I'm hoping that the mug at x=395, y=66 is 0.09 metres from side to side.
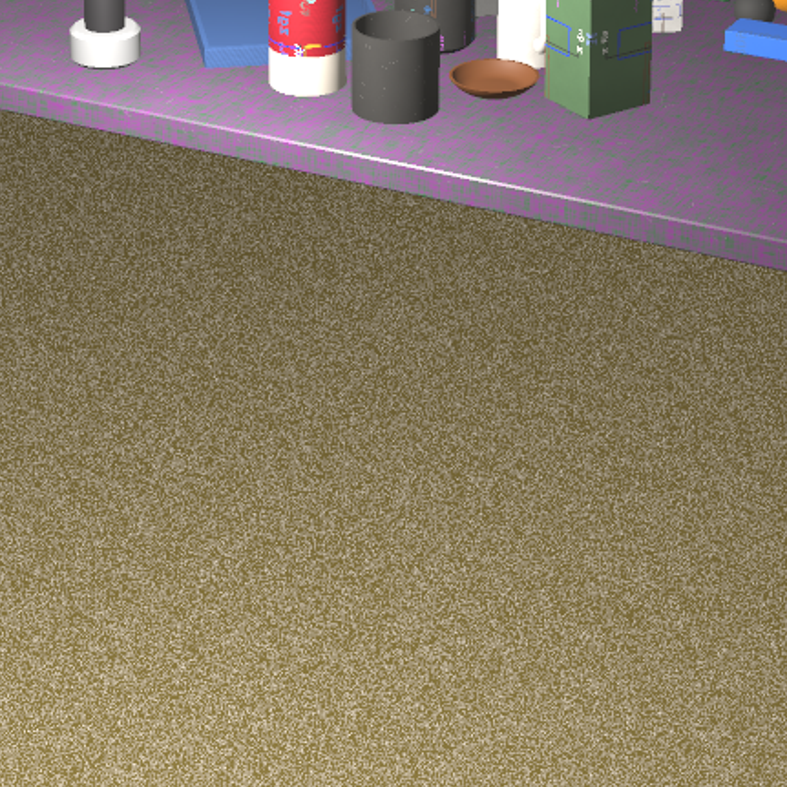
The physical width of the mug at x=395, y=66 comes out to 0.08 metres.
